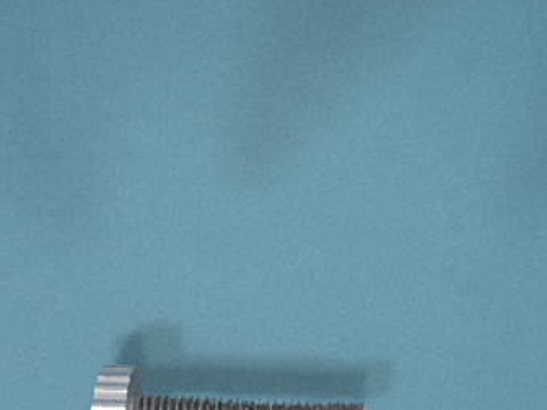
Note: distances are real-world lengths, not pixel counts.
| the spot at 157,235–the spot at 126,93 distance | 3.7 cm |
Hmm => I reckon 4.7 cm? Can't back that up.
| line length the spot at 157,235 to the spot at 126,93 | 3.7 cm |
